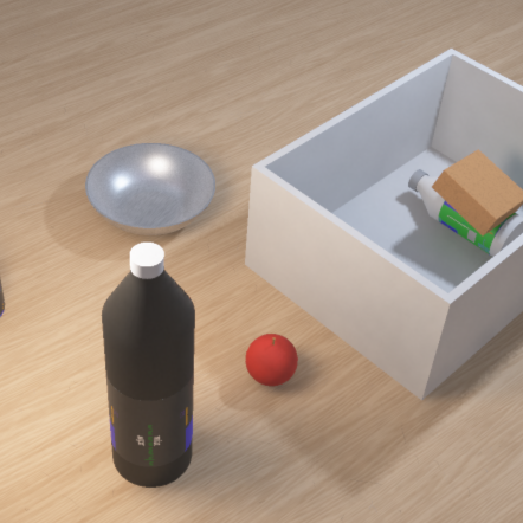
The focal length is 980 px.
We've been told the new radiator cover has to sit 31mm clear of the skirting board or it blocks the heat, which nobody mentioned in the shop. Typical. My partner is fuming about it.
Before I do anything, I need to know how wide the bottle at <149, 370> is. Probably around 84mm.
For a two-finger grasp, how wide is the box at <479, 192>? The box at <479, 192>: about 97mm.
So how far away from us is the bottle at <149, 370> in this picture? Depth: 910mm.
